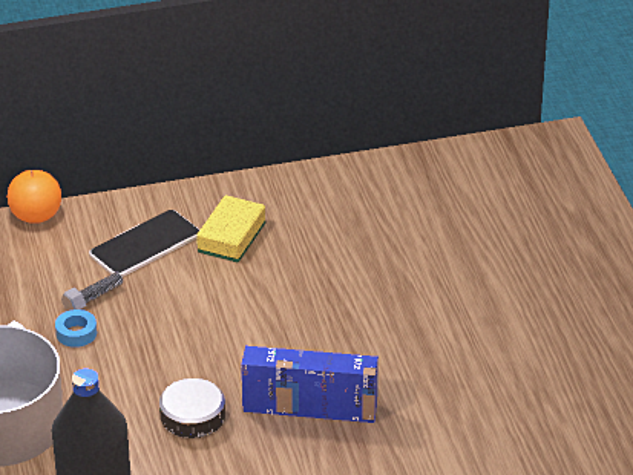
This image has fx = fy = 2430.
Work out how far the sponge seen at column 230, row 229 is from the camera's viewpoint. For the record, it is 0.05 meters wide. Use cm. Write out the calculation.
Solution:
Real size: about 5.0 cm, as given
Edge pixels: (210, 214), (252, 242)
Size in pixels = sqrt((252 - 210)^2 + (242 - 214)^2) = 50 px
Depth = focal length * real size / size in pixels = 2430 * 5.0 / 50 = 243.0 cm
